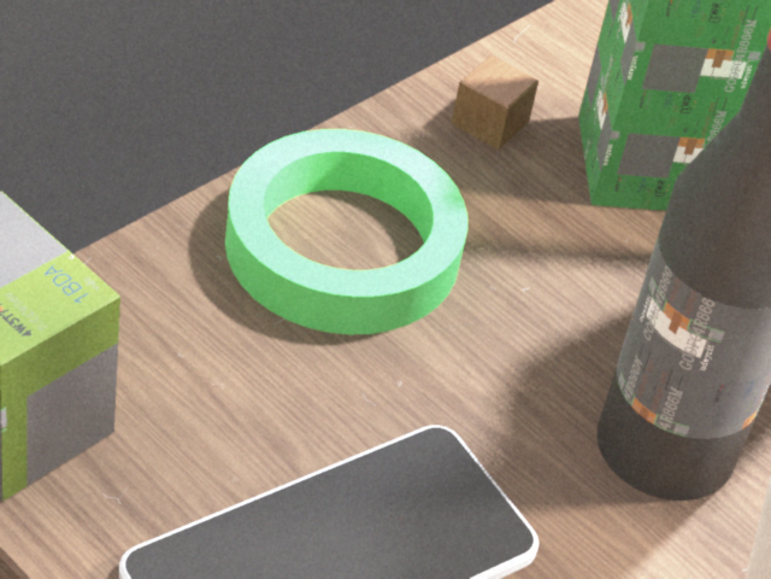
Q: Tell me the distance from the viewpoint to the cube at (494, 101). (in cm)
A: ~92.4 centimetres
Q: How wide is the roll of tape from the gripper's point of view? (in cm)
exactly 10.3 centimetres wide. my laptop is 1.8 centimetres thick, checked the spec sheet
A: 10.3 centimetres
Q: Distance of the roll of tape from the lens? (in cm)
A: ~82.7 centimetres
